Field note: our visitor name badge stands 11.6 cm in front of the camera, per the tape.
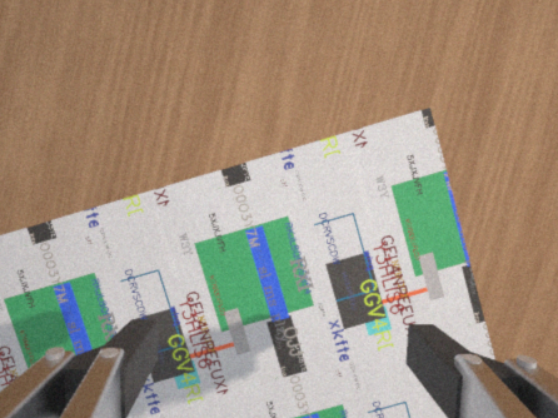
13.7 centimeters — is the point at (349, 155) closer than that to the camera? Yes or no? No
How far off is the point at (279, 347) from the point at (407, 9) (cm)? 18.3 centimeters
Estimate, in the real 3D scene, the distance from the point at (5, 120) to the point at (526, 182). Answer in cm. 26.6 centimeters
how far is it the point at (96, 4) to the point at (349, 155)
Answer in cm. 14.7 centimeters
